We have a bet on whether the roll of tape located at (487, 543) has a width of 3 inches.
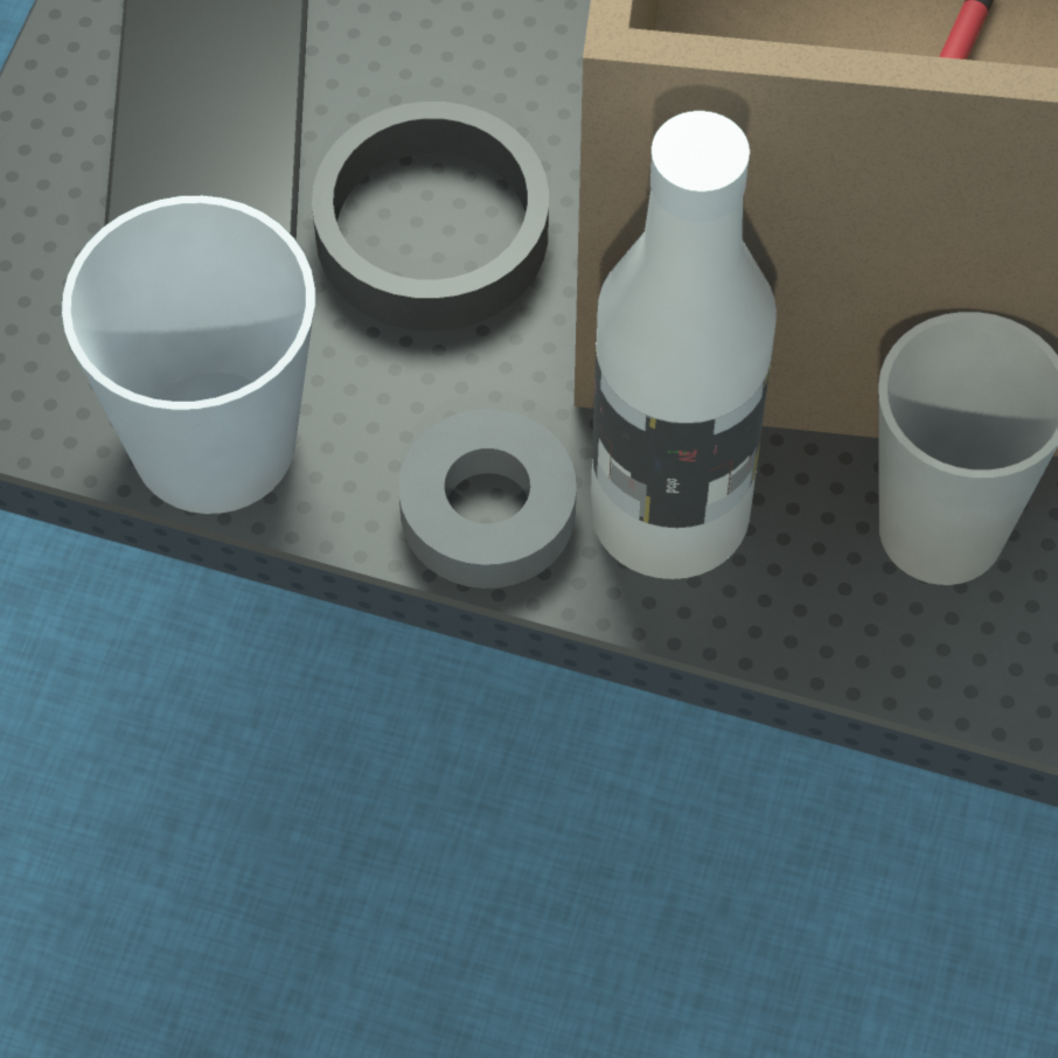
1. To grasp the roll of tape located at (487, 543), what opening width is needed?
Approximately 2.6 inches
